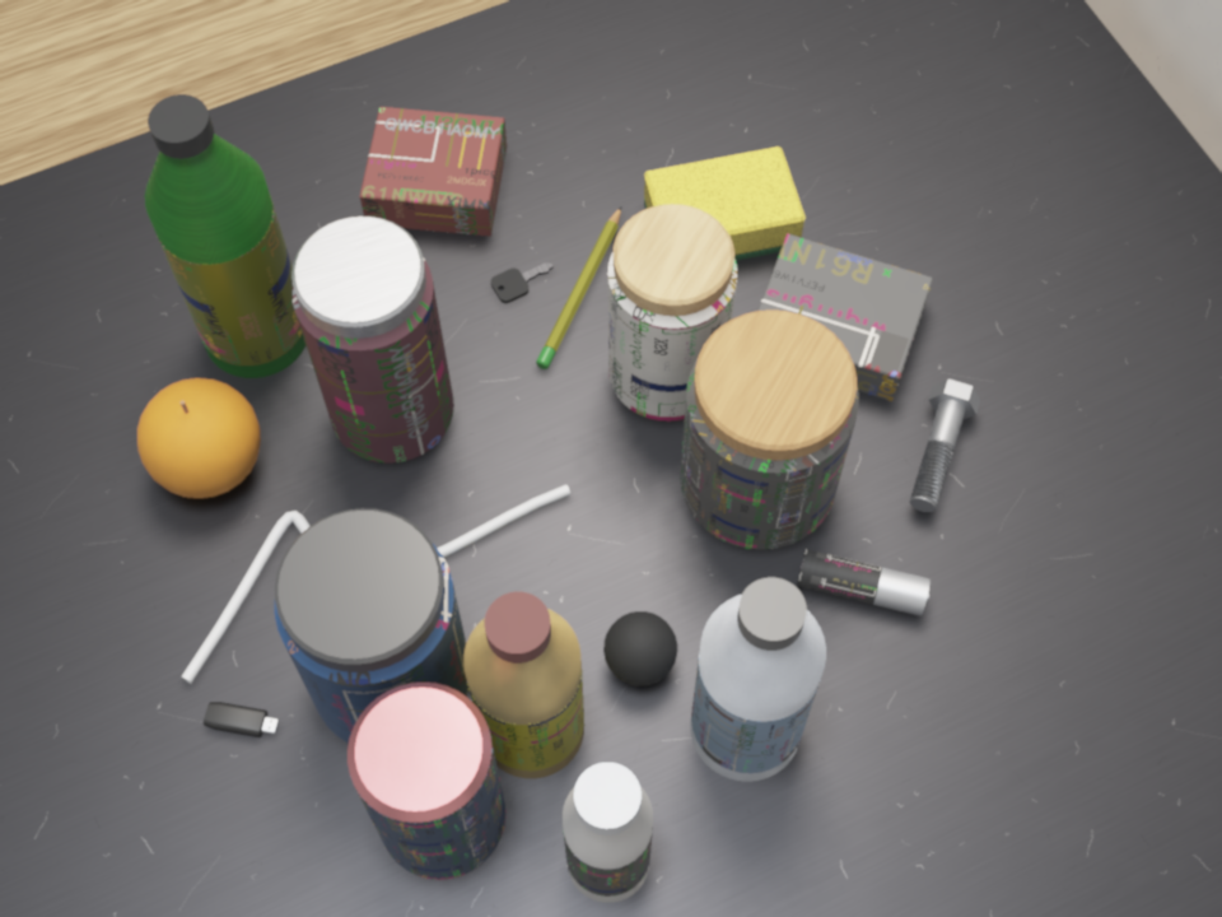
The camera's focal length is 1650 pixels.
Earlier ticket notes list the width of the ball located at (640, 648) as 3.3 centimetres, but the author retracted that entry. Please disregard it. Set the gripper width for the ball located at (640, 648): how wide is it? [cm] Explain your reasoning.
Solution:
Distance ≈ 87.1 cm
Edges: (603, 648), (676, 648)
Apparent size = 676 - 603 = 73 px
Physical size = distance * apparent size / focal length = 87.1 * 73 / 1650 = 3.9 cm
